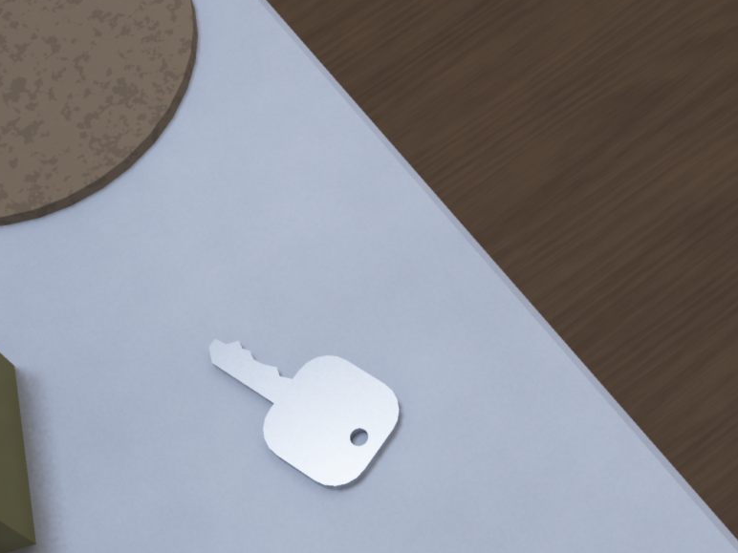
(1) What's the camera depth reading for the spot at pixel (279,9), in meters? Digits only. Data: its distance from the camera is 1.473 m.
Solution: 1.473
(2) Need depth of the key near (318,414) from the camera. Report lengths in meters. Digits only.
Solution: 0.285
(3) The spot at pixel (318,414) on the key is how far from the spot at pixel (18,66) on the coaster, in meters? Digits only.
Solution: 0.125
